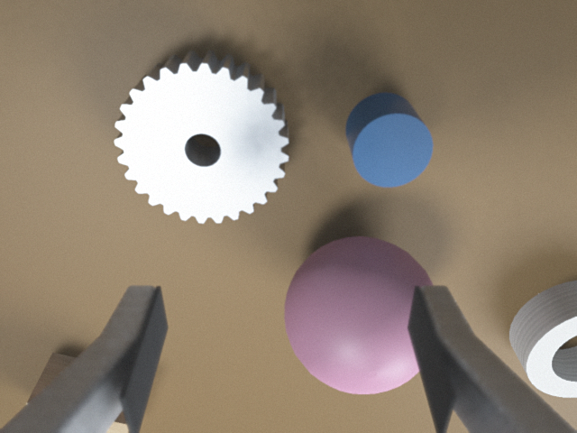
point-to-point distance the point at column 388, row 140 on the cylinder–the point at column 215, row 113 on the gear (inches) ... 2.2
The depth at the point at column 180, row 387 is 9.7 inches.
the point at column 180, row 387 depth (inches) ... 9.7
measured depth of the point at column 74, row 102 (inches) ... 6.7
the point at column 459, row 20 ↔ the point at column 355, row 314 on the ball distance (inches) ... 3.9
